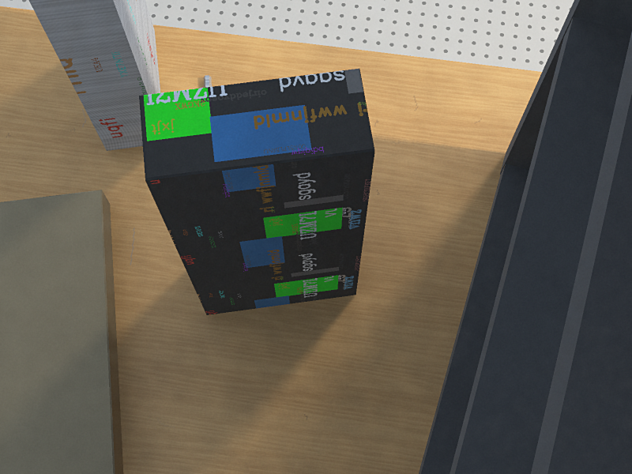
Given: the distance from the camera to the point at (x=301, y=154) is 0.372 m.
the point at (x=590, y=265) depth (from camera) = 0.209 m
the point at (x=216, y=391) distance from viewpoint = 0.55 m
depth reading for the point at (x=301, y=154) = 0.372 m
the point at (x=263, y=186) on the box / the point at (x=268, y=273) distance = 0.124 m
